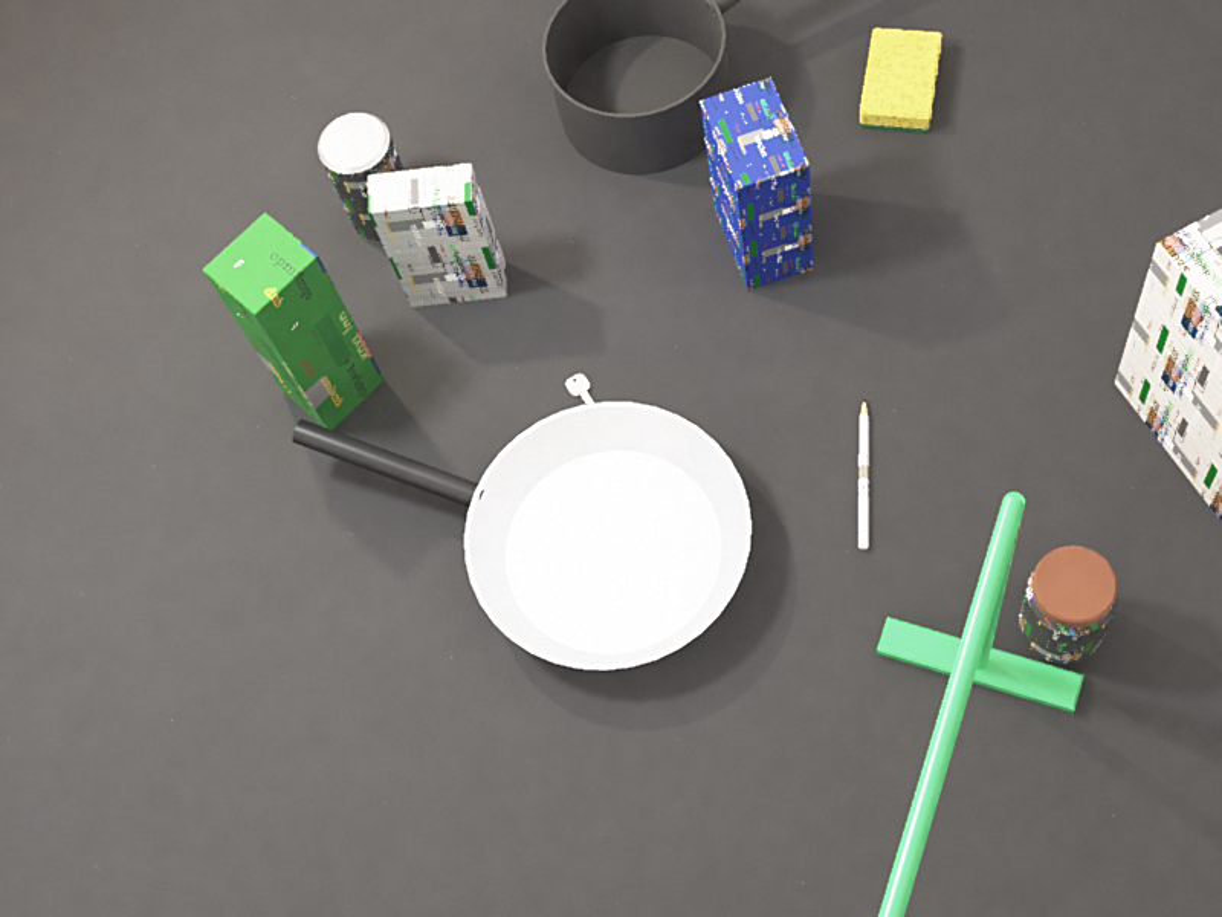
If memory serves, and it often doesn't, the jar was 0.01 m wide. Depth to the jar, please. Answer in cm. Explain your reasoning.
Actual size ≈ 6.6 cm
Edge pixels: (1025, 590), (1110, 618)
Size in the image = √((1110 − 1025)² + (618 − 590)²) = 89 px
Focal length ≈ 1690 px
Depth = focal length × actual size ÷ size in the image = 1690 × 6.6 ÷ 89 = 125.3 cm
